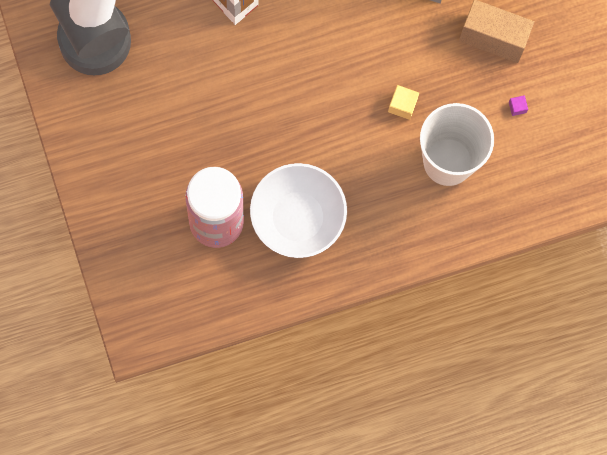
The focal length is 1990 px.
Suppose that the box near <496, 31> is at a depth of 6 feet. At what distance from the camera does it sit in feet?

6 feet

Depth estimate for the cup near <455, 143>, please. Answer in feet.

6.1 feet

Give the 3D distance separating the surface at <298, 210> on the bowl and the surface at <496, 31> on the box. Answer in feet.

0.8 feet

